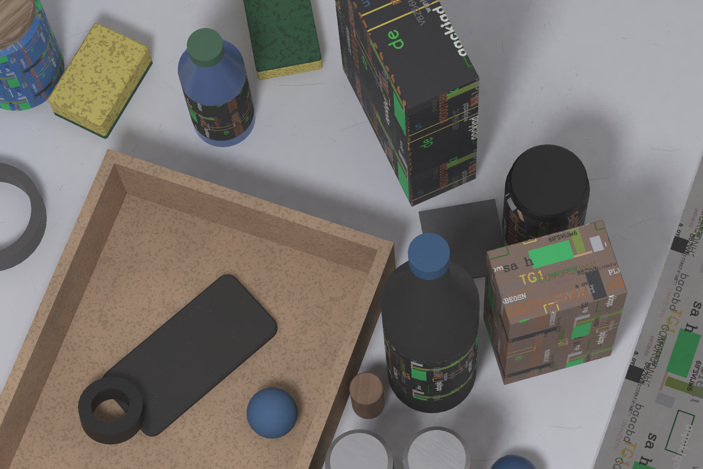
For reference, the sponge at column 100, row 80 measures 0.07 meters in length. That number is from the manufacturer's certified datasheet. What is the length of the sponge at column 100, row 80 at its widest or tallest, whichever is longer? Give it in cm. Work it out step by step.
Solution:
Actual size = 7.0 cm (as stated)
No estimate is needed, so the answer is 7.0 cm.
